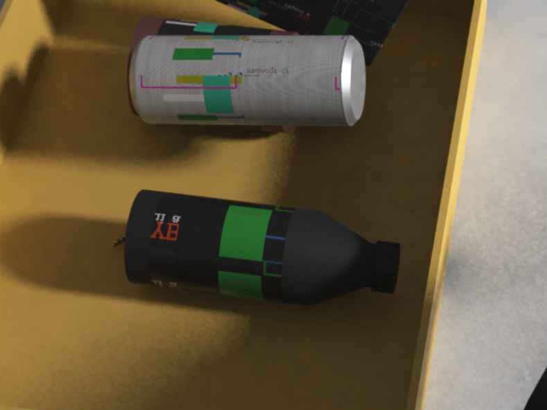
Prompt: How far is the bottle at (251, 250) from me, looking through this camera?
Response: The camera is 782 mm from the bottle at (251, 250).

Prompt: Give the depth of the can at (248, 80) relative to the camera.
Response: It's roughly 796 mm from the lens.

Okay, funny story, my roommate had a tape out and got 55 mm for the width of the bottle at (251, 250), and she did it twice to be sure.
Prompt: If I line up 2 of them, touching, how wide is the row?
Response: It works out to 110 mm.

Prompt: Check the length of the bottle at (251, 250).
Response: 157 mm.

